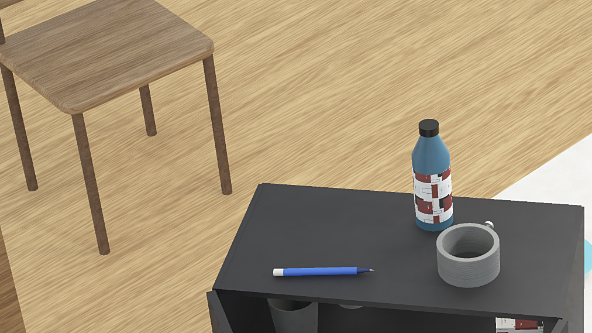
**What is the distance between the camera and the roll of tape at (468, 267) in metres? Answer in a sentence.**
It's 2.53 m away.

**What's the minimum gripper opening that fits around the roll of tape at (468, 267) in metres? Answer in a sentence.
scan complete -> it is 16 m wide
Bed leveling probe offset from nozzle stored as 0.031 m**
Roughly 0.09 m. The 16 m figure must have the wrong number or unit.

